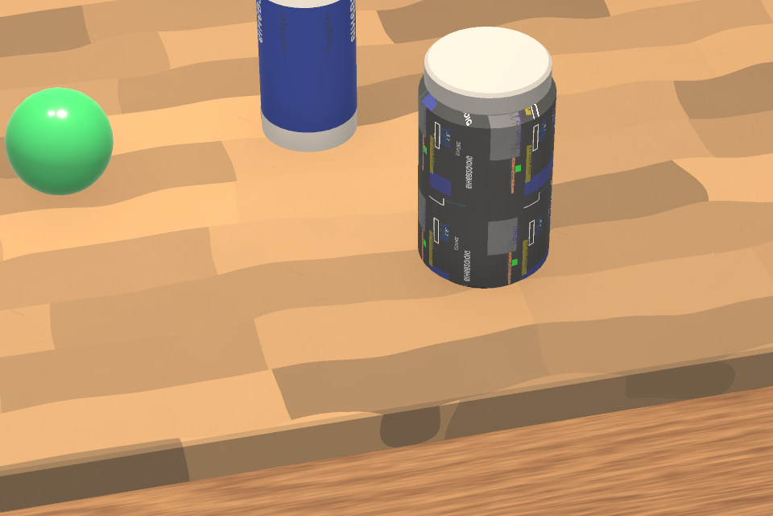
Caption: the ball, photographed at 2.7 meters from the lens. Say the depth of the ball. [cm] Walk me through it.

Distance = 270.0 cm, as given
No estimate is needed, so the answer is 270.0 cm.
